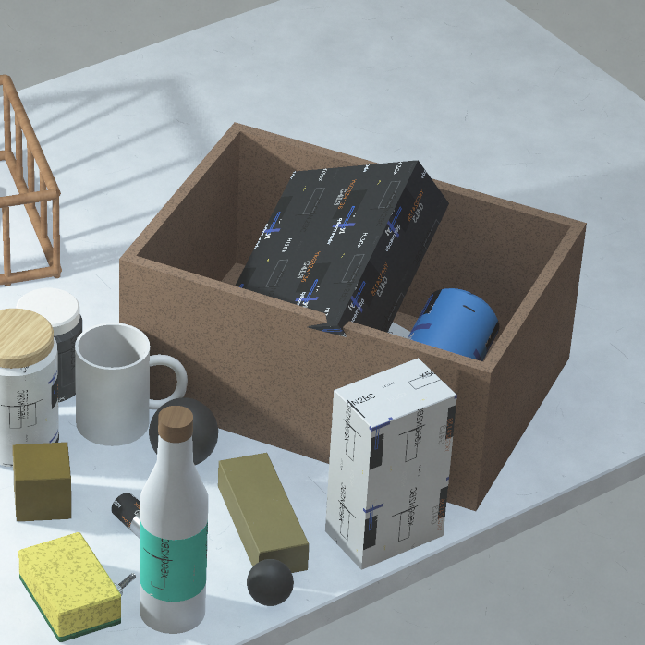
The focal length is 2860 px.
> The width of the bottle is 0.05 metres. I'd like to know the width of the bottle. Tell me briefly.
0.05 metres wide.
